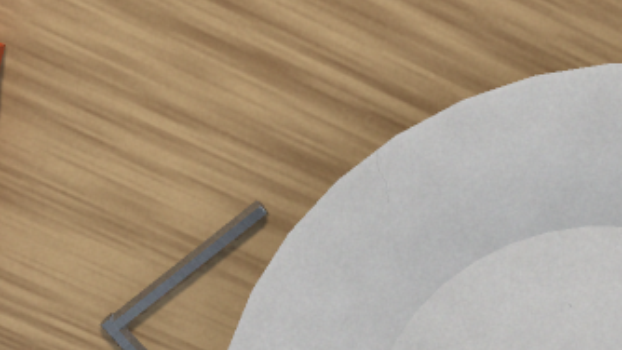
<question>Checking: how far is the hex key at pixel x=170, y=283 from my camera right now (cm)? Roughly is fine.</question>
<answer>25cm</answer>
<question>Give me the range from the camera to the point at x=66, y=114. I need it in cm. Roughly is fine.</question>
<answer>24cm</answer>
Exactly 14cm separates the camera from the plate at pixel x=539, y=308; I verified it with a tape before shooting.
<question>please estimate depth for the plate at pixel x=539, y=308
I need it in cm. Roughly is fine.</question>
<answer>14cm</answer>
